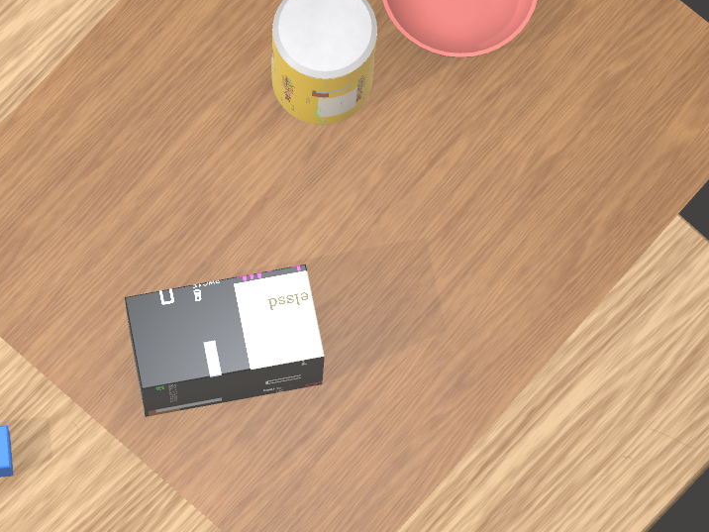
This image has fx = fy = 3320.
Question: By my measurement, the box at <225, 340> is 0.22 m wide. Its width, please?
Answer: 0.22 m.

